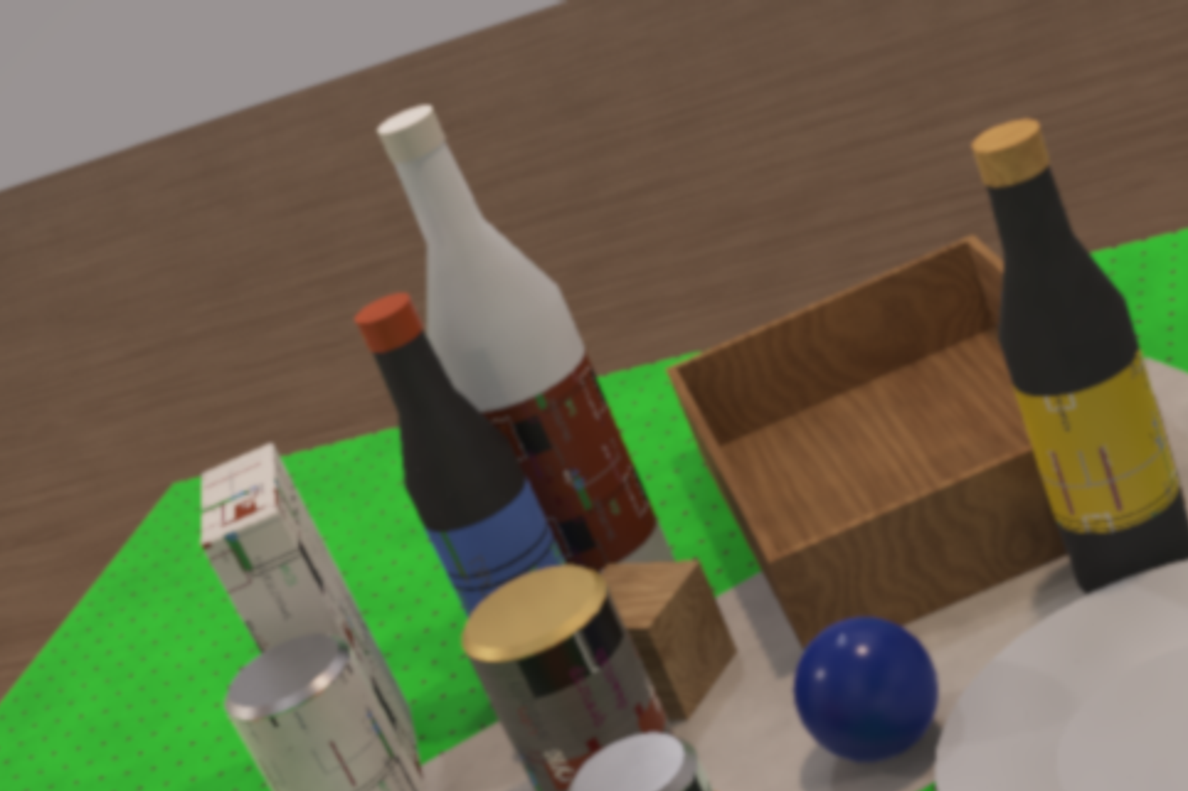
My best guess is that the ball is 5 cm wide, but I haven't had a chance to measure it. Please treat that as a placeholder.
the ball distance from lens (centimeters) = 91
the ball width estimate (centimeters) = 6
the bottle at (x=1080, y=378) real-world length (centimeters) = 22
